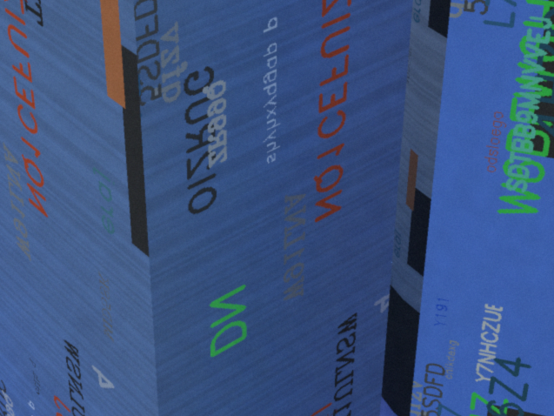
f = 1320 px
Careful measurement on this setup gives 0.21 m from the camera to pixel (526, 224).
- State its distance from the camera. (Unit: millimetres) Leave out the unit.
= 210
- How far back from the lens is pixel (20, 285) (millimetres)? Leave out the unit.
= 295
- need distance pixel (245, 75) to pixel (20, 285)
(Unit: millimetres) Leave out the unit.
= 91
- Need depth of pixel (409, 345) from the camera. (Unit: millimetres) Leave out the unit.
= 342
